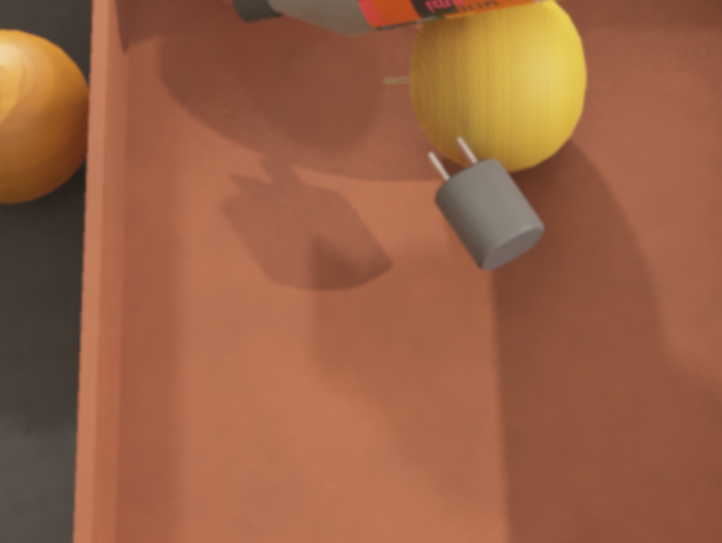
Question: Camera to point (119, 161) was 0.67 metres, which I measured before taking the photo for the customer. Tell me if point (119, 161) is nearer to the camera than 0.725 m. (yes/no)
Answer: yes

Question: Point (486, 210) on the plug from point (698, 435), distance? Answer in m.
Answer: 0.095 m

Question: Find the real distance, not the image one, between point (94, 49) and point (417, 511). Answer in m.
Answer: 0.17 m

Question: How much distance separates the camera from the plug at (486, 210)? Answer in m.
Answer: 0.633 m

